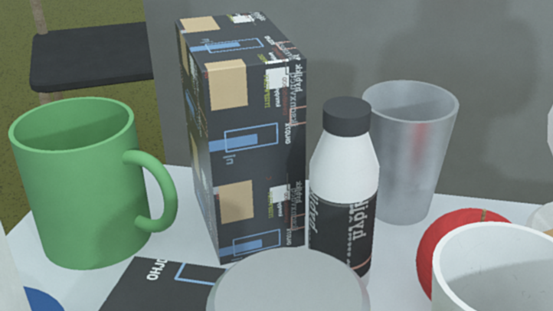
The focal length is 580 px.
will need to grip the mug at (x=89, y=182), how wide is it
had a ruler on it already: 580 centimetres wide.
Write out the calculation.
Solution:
580 centimetres can't be right, so I'll go by the picture.
Distance from the camera ≈ 40.0 cm
Edges: (28, 200), (157, 160)
Apparent size = √((157 − 28)² + (200 − 160)²) = 135 px
Real size = distance from the camera × apparent size / focal length = 40.0 × 135 / 580 = 9.3 cm
